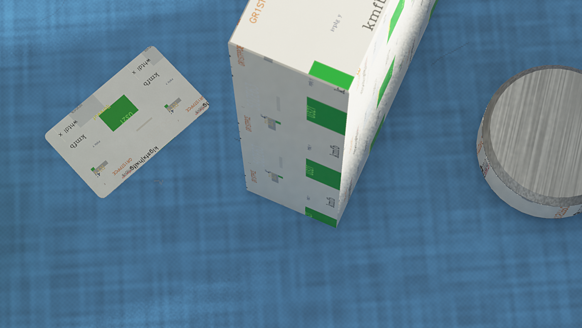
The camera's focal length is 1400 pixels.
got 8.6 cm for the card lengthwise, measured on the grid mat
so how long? 8.6 cm
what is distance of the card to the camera about 83.8 cm
